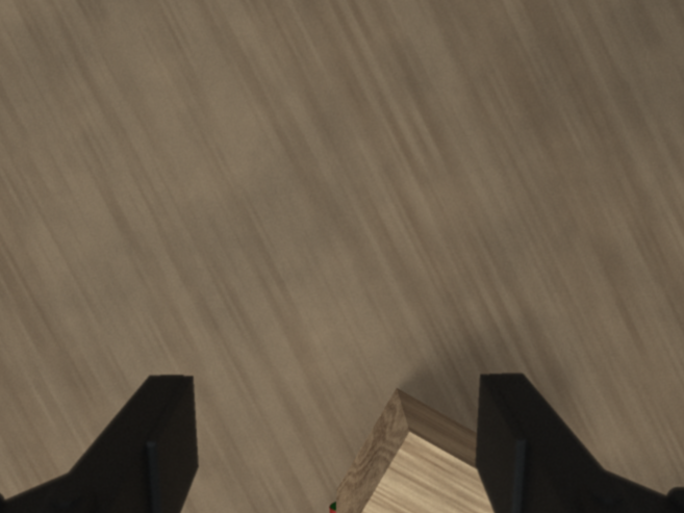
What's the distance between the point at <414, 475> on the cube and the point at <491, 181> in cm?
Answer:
Measured point to point, the point at <414, 475> on the cube and the point at <491, 181> are 14.2 centimeters apart.
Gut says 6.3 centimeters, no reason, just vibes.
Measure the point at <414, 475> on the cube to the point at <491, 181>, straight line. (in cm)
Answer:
From the point at <414, 475> on the cube to the point at <491, 181> it is 14.2 centimeters.
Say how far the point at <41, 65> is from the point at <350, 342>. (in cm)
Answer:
The straight-line distance between the point at <41, 65> and the point at <350, 342> is 20.3 centimeters.
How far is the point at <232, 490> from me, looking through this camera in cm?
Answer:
The camera is separated from the point at <232, 490> by 30.8 centimeters.
